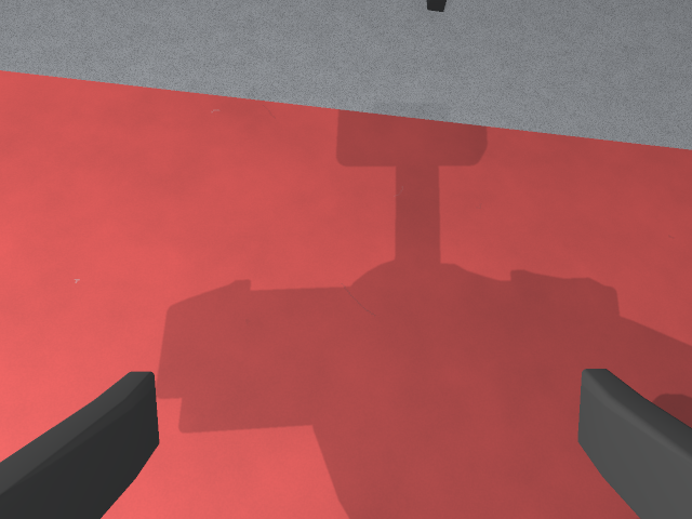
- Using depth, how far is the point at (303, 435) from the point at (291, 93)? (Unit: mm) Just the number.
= 1539
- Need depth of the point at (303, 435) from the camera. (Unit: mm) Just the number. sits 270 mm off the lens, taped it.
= 270
